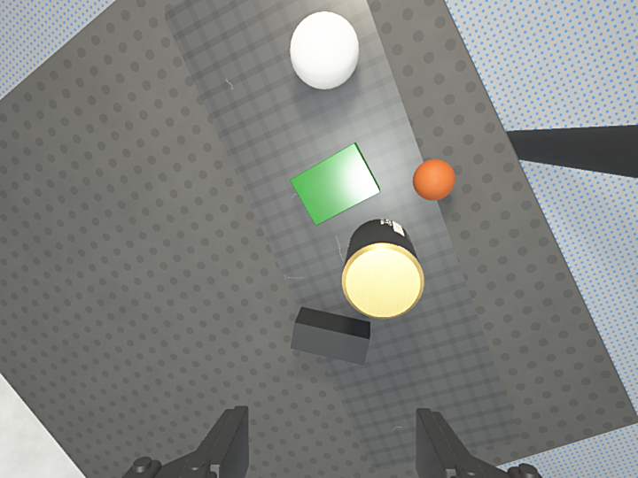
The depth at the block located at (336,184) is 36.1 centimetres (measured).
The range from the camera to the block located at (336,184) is 36.1 centimetres.
